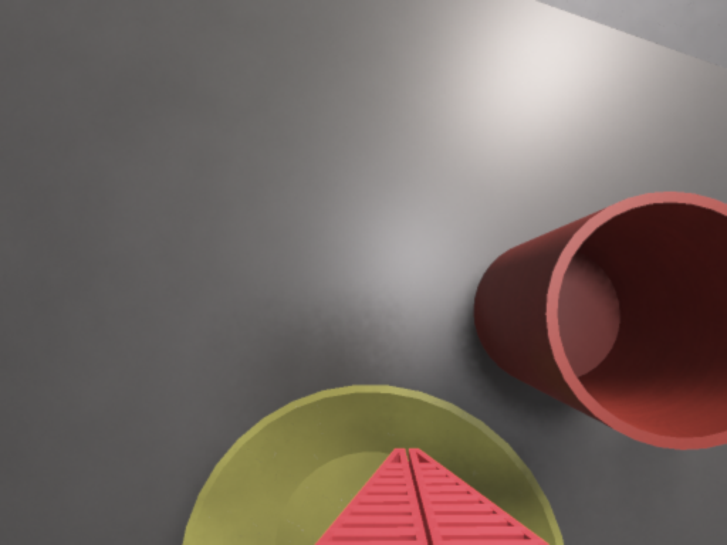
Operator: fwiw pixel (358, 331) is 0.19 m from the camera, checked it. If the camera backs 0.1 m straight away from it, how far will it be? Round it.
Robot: 0.29 m.
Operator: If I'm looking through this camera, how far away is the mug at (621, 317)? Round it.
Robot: Approx. 0.18 m.
